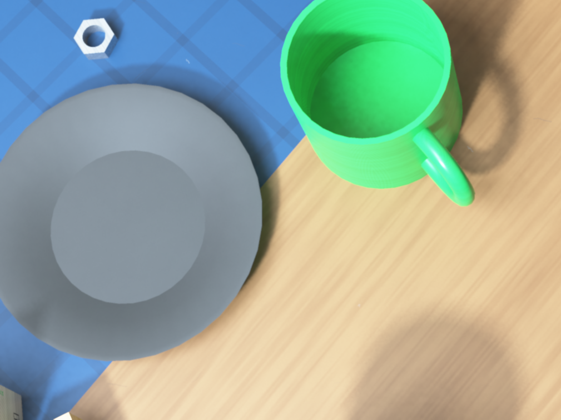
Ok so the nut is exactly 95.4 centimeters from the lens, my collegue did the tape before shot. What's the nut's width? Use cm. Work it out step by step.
Distance = 95.4 cm (your figure)
Opposite edges: (81, 49), (111, 29)
Size in the image = √((111 - 81)² + (49 - 29)²) = 36 px
Focal length ≈ 1860 px
Real size = distance × size in the image / focal length = 95.4 × 36 / 1860 = 1.8 cm
